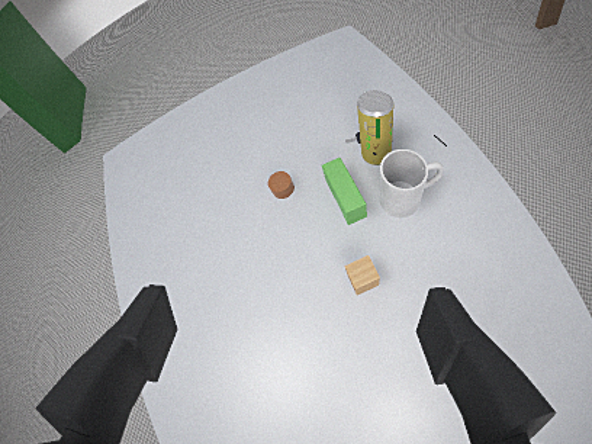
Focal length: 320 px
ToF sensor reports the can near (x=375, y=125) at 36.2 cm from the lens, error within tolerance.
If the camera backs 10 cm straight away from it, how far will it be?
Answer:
46.2 cm
